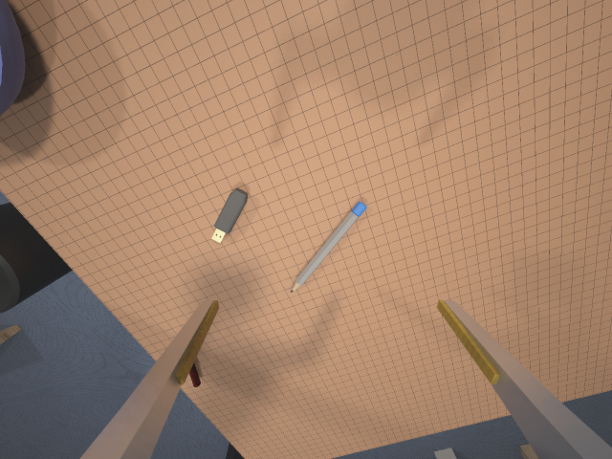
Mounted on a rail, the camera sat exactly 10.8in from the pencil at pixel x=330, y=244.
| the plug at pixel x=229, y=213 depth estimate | 10in |
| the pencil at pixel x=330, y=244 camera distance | 10.8in |
